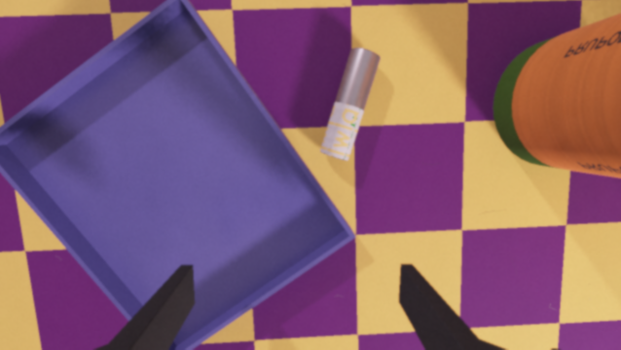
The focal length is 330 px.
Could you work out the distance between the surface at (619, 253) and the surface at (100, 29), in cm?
Roughly 29 cm.

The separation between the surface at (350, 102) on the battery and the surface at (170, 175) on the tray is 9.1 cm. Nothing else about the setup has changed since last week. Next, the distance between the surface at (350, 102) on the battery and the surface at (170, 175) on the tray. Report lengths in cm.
Straight line: 9.1 cm.

